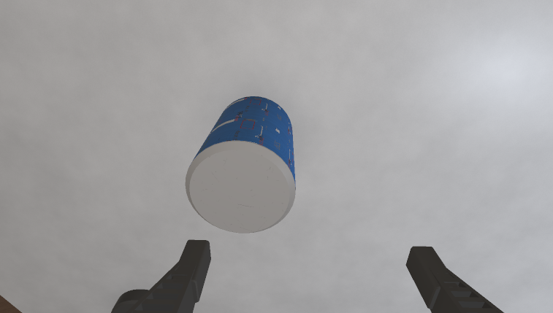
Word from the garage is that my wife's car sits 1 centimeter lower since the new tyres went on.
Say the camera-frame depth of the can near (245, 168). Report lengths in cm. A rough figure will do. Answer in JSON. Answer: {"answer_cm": 18}
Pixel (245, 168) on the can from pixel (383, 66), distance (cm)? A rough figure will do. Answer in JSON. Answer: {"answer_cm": 16}
